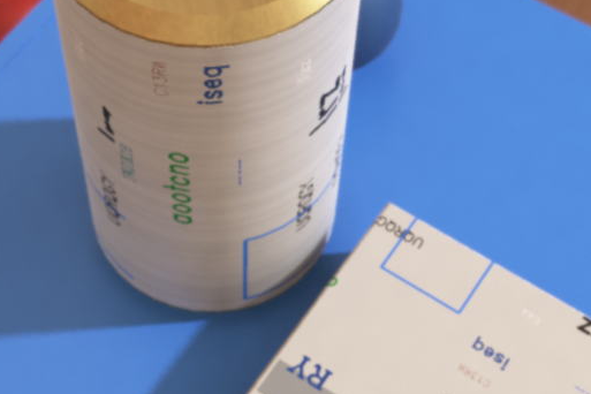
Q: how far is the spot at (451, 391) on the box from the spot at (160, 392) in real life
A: Somewhere around 7.5 cm.
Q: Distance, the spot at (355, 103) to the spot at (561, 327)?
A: Just about 9.8 cm.
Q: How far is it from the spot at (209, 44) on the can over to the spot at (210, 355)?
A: It comes to 11.9 cm.
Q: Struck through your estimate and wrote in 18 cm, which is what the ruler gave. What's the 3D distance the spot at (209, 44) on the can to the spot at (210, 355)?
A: It's 18 cm, as stated.
